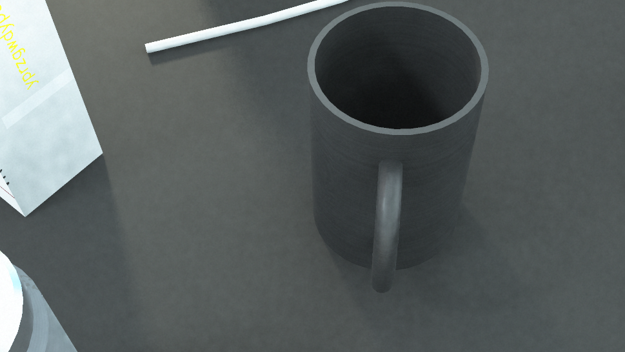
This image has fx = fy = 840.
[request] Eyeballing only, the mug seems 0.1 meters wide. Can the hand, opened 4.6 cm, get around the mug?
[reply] Nope
